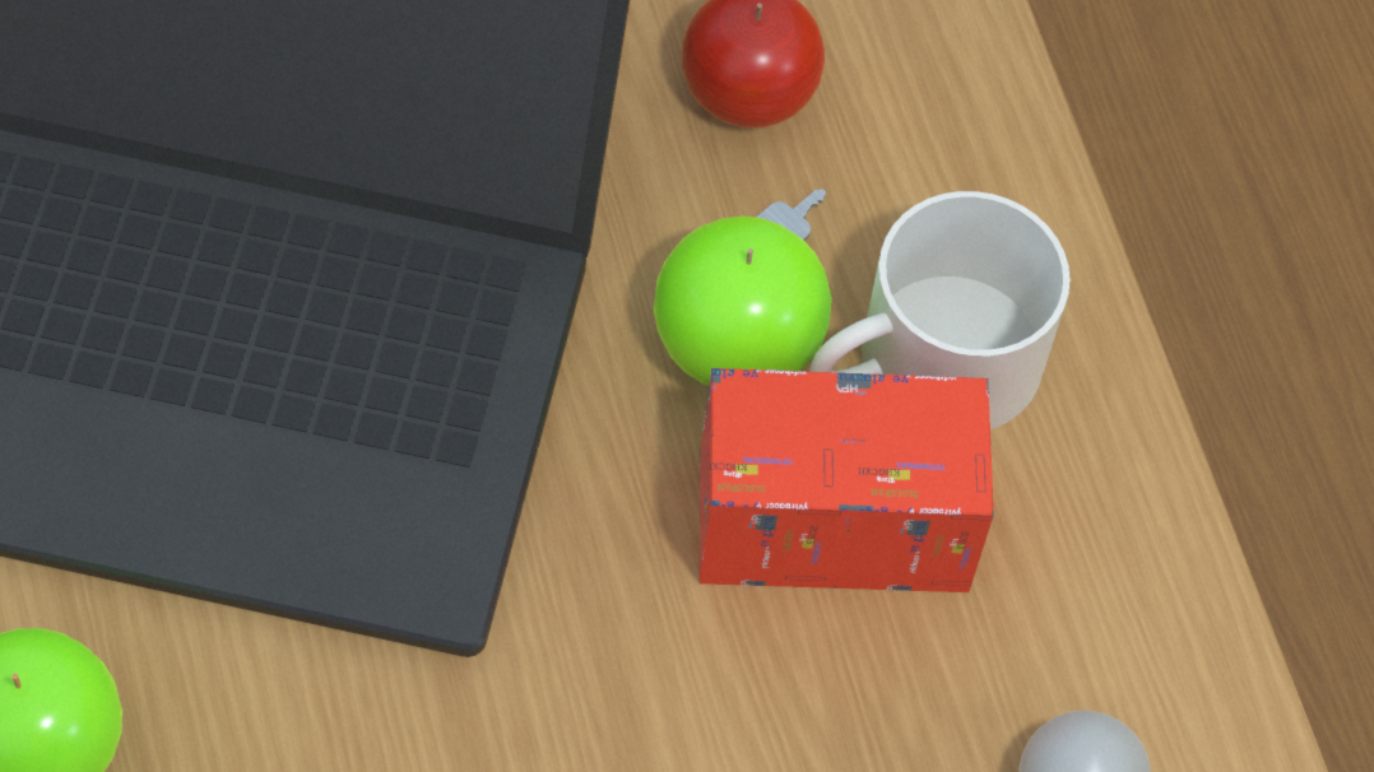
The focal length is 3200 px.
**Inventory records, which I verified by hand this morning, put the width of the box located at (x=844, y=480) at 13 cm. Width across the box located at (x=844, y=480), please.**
13 cm.

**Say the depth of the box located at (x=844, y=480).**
142 cm.

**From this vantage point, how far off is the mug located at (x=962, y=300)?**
156 cm.

